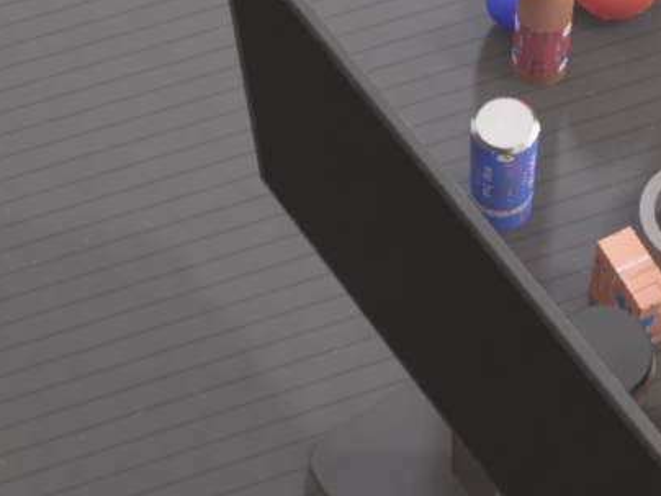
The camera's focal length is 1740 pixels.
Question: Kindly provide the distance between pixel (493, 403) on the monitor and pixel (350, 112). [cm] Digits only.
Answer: 21.1

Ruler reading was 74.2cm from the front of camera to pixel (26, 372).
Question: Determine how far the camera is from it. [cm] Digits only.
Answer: 74.2

